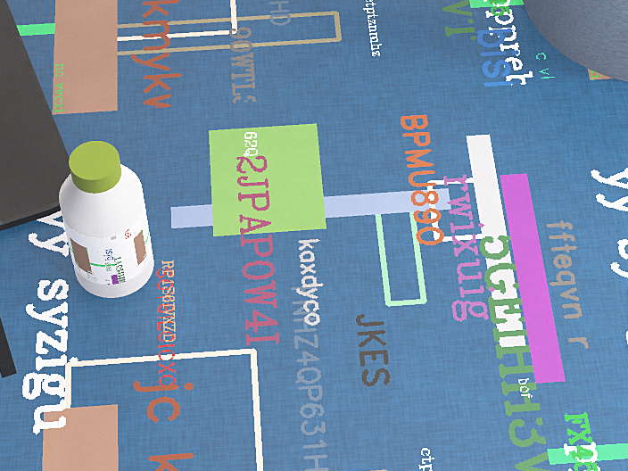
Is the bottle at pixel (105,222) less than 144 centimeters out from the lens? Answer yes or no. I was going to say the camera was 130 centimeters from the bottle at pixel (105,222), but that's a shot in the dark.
Yes.
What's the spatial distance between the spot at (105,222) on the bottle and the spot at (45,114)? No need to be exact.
17 centimeters.
